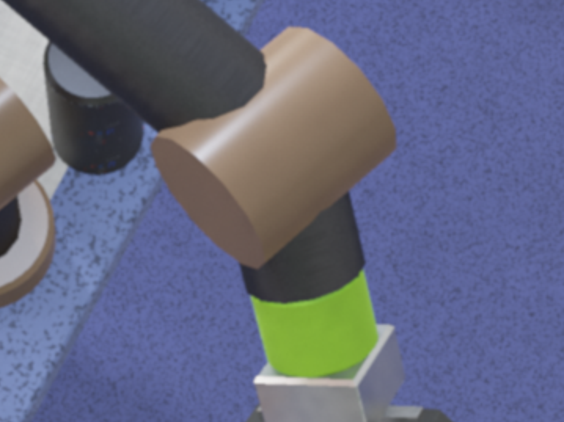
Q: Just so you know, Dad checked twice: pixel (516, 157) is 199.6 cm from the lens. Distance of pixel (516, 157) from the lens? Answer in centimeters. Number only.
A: 199.6
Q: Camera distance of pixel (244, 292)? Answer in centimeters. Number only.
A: 191.6
